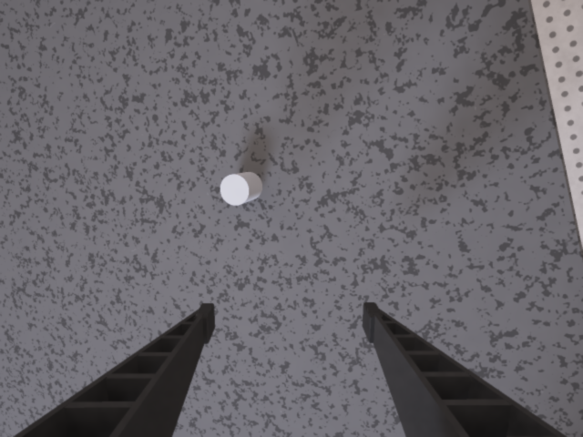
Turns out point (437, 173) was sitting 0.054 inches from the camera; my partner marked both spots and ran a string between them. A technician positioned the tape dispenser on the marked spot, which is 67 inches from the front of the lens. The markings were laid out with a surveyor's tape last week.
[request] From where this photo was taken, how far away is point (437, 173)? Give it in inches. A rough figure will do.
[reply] I think there's been a mix-up: it looks like 8 inches, not 0.054 inches.
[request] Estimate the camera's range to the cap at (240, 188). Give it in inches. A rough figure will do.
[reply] 8 inches.
